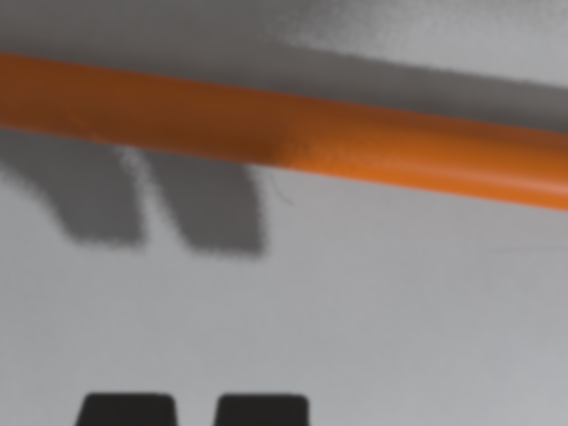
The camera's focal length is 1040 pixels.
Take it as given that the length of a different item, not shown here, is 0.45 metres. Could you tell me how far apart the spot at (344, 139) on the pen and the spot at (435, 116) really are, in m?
~0.01 metres
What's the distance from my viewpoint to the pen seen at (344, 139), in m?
~0.104 metres
